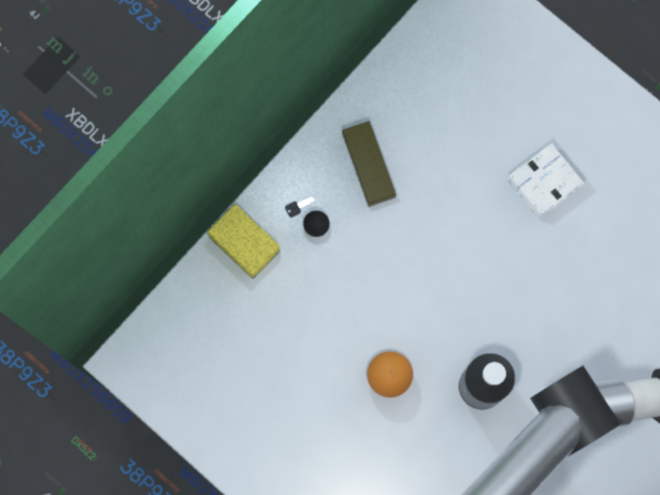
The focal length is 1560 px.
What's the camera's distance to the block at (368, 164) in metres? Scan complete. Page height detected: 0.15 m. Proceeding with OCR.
2.3 m
